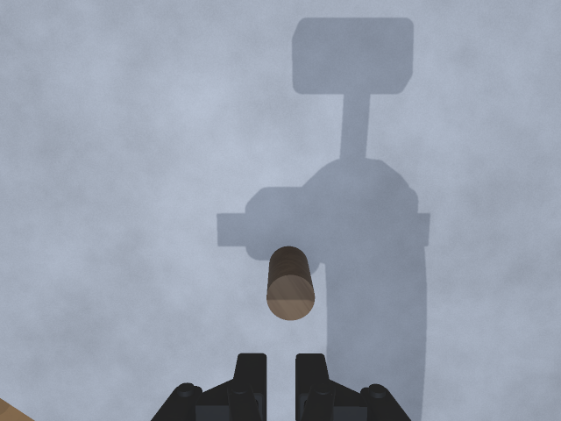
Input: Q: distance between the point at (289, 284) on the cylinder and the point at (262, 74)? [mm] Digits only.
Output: 130
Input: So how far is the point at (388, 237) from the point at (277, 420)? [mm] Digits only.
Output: 157
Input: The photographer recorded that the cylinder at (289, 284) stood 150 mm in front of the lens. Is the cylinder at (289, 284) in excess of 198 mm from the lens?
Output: No.
